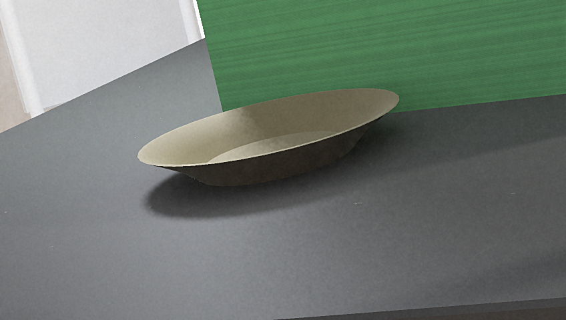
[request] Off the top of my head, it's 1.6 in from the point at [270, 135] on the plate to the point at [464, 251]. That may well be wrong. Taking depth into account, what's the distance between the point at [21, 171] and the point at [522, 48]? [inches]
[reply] It's about 13.8 in.
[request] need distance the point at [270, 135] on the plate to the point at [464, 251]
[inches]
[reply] It's about 9.9 in.
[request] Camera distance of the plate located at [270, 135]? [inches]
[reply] Estimated at 22.4 in.
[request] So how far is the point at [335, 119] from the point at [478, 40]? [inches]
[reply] Around 3.7 in.
